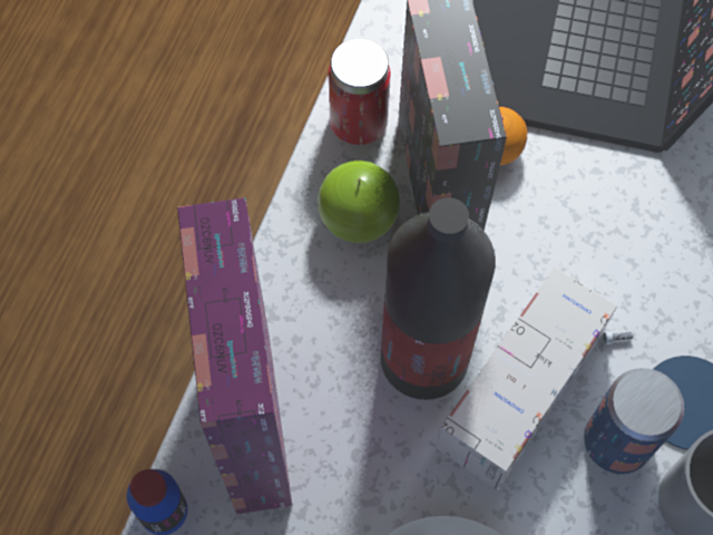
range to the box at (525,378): 107.8 centimeters
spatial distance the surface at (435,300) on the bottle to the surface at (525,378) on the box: 19.6 centimeters
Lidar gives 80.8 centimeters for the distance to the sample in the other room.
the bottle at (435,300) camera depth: 92.4 centimeters
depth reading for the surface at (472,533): 107.1 centimeters
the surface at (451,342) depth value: 100.2 centimeters
